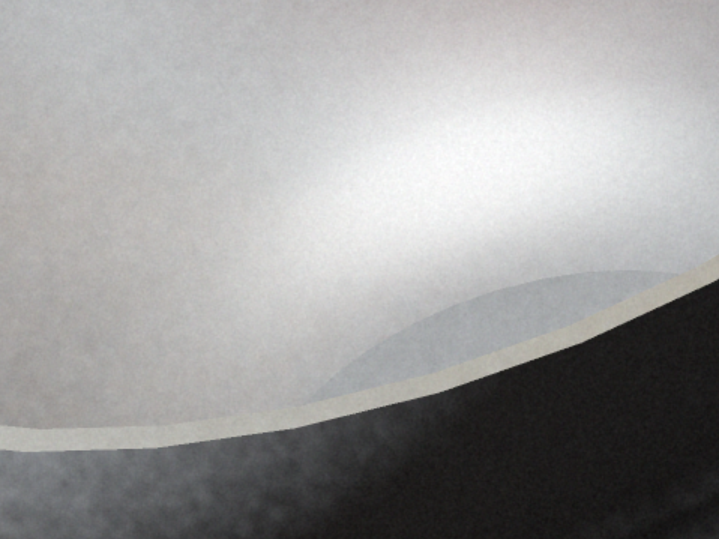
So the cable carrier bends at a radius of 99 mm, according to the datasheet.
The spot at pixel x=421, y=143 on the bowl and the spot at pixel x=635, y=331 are 121 mm apart.
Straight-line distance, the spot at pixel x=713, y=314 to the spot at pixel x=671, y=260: 100 mm.
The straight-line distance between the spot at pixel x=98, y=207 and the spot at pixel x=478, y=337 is 41 mm.
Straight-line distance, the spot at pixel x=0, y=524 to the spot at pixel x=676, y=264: 104 mm.
